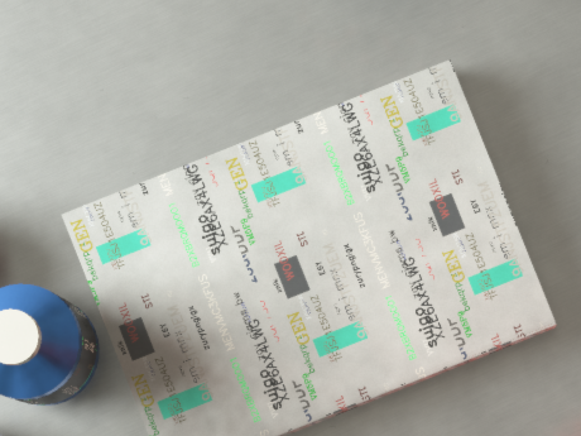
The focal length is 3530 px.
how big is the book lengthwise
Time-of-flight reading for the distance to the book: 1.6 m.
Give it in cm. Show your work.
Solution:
Distance ≈ 160.0 cm (as stated)
Endpoints: (115, 348), (503, 193)
Span in the image = sqrt((503 - 115)^2 + (348 - 193)^2) = 418 px
Actual span = distance * span in the image / focal length = 160.0 * 418 / 3530 = 18.9 cm
